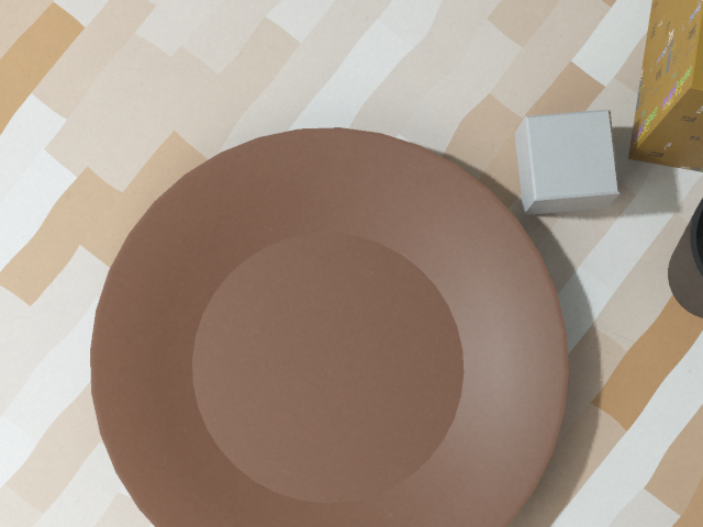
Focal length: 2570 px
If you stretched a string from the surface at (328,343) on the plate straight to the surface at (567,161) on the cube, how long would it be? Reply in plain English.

0.16 m or so.

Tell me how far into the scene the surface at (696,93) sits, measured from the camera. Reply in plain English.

1.22 m.

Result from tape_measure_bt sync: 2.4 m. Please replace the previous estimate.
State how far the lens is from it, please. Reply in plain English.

That's given as 2.4 m.

